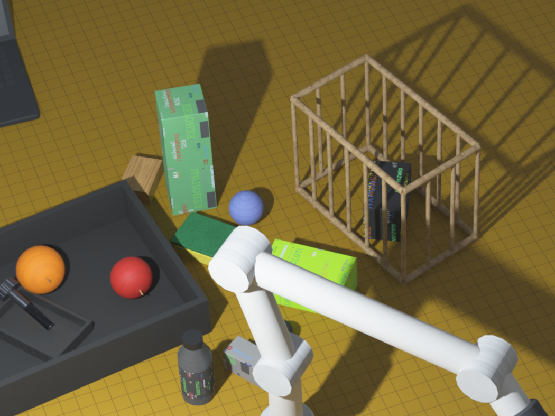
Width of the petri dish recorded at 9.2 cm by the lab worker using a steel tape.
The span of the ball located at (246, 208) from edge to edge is 6 cm.
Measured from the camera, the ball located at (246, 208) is 336 cm away.
